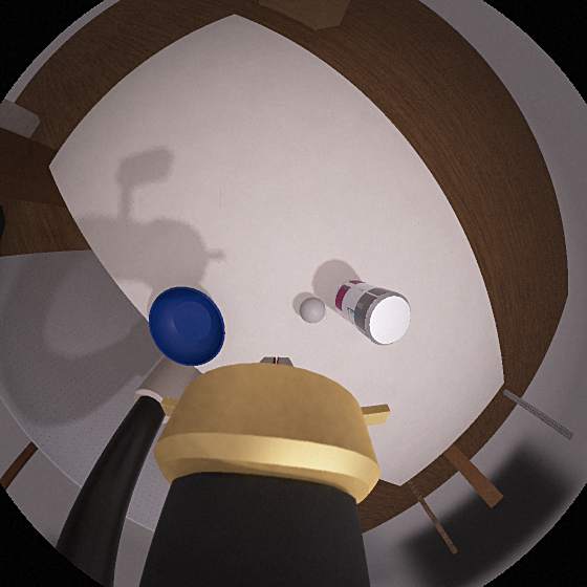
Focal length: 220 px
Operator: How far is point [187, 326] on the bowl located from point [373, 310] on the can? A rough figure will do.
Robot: 11 in
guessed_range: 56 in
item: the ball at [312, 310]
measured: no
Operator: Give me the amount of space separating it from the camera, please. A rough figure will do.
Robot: 12 in
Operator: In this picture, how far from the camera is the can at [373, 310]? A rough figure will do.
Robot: 9 in
